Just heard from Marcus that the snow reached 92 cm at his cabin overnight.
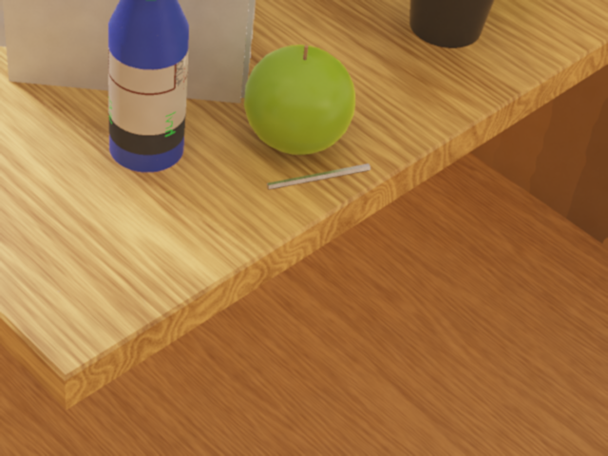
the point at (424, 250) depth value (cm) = 201.9
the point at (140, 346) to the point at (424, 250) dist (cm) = 128
